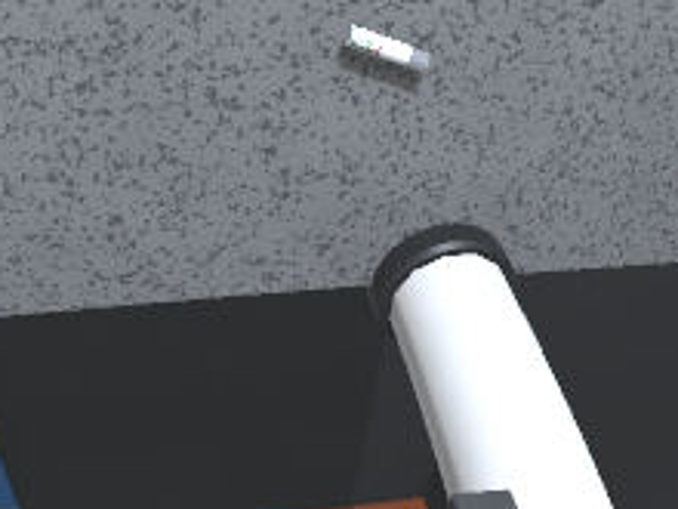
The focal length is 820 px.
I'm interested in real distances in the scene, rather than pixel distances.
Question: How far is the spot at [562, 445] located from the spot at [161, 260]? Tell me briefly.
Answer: It's about 24 centimetres.

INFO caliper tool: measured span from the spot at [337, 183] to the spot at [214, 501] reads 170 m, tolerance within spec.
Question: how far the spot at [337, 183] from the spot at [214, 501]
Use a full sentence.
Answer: Roughly 172 centimetres. The 170 m figure must have the wrong number or unit.

